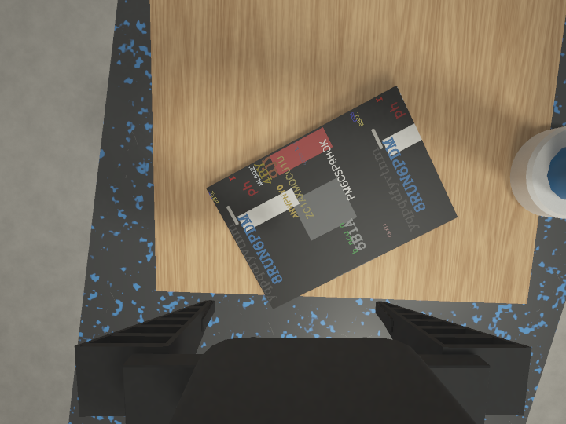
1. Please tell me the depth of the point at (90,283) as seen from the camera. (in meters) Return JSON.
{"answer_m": 0.271}
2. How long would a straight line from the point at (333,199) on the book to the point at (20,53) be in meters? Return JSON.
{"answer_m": 1.265}
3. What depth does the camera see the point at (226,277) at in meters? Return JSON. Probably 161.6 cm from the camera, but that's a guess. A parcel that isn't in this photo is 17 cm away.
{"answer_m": 0.268}
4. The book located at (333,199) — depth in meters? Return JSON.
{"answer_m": 0.247}
